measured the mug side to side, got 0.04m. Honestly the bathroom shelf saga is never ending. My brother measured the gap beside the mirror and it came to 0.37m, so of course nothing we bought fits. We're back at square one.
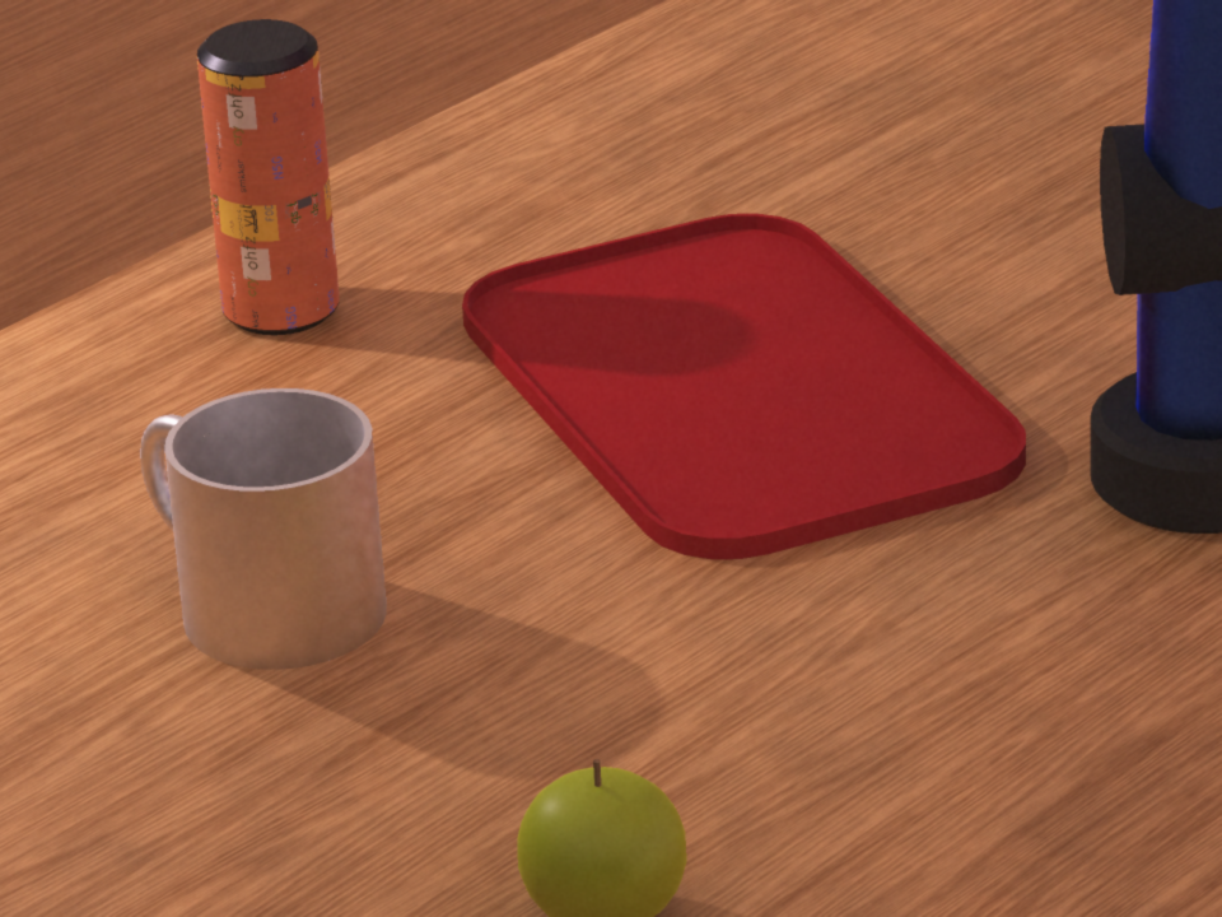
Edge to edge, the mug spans 0.04m.
